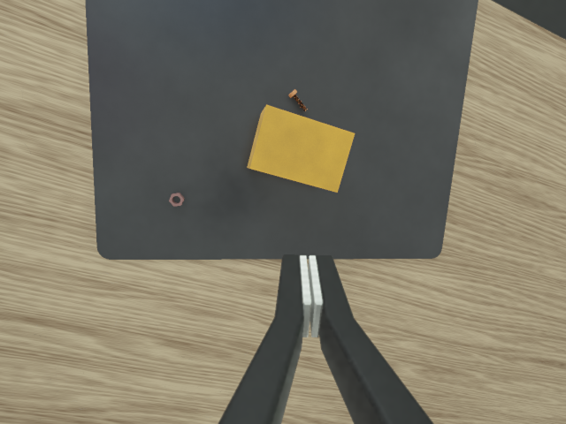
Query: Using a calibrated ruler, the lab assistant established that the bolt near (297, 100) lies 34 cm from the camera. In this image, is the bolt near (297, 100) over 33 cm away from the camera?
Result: yep
